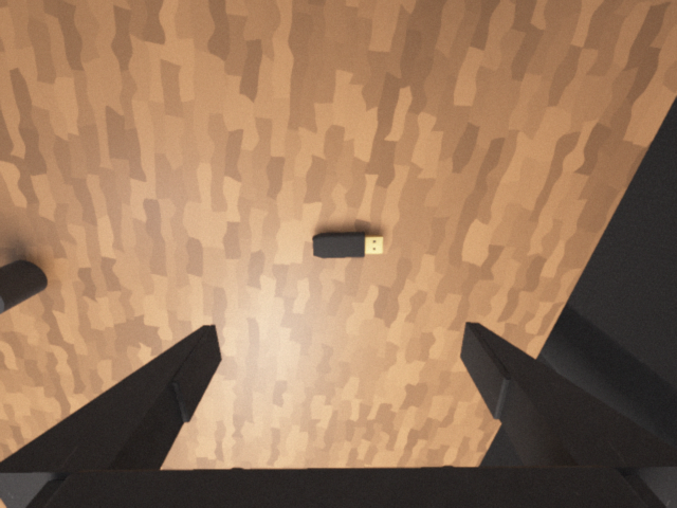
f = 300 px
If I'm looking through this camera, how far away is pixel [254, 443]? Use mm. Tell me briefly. Around 289 mm.
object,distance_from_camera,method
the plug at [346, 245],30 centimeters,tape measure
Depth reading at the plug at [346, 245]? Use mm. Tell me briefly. 300 mm.
